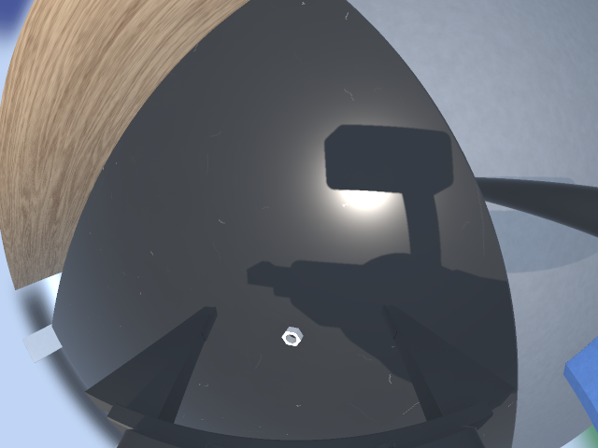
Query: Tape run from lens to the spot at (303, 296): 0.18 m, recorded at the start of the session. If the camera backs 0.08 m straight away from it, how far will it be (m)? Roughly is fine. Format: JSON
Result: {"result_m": 0.26}
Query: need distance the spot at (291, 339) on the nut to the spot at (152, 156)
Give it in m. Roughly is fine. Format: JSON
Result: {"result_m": 0.22}
